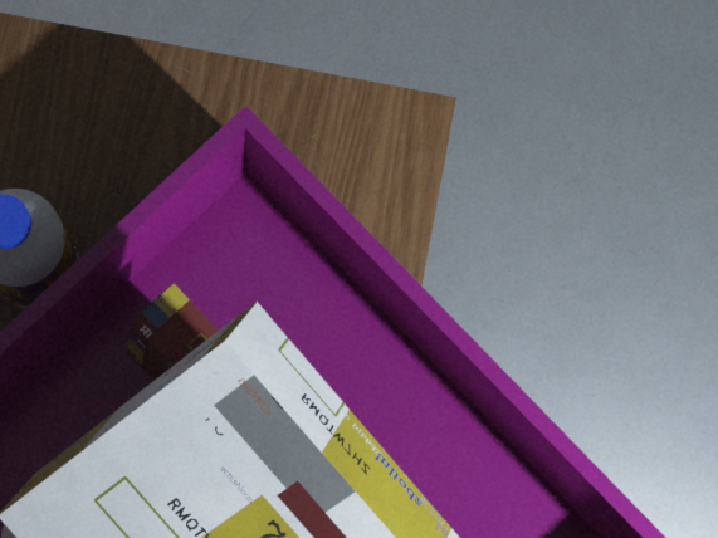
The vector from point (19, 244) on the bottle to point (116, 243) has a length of 6 centimetres.
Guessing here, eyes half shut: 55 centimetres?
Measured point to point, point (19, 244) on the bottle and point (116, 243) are 6 centimetres apart.
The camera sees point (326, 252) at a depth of 127 centimetres.
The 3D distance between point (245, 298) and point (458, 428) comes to 16 centimetres.
